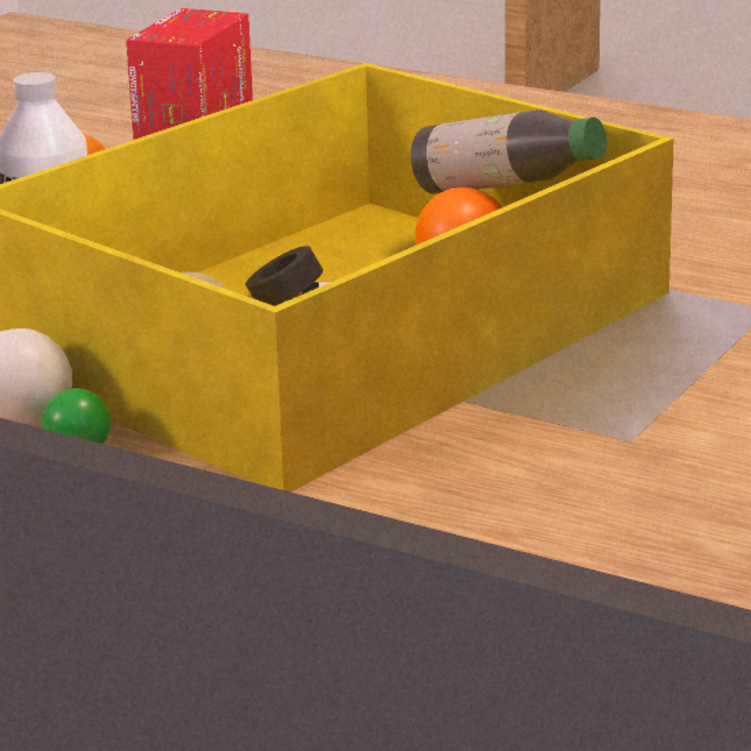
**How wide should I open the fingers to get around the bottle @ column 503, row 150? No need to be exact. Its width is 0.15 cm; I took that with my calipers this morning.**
0.15 cm can't be right. It looks like about 5 cm.

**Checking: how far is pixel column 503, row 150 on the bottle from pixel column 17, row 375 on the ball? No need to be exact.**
40 cm

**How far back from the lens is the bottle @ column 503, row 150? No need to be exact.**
149 cm

